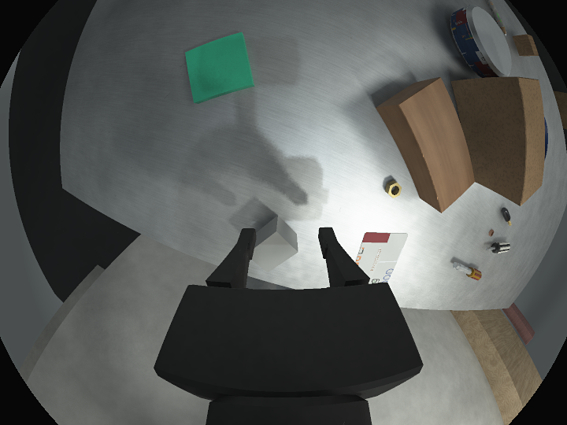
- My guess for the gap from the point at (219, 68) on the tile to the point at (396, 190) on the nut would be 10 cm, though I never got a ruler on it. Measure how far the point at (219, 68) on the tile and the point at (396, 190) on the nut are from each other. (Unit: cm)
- 17.6 cm
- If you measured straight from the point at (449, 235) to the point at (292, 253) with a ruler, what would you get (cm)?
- 19.8 cm
